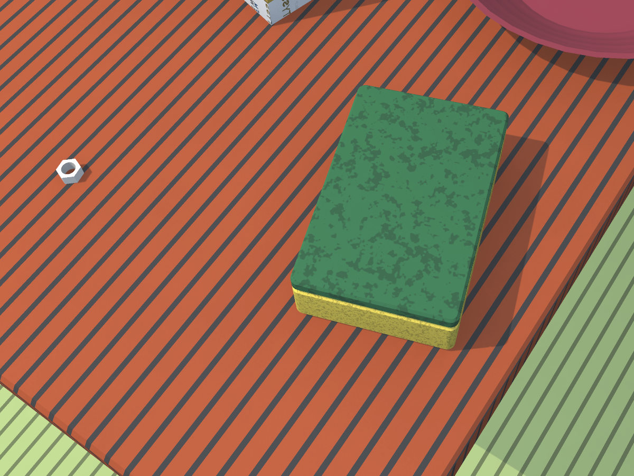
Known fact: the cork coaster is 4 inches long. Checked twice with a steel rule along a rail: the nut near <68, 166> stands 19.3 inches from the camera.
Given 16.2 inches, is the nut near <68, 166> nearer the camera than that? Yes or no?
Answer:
no
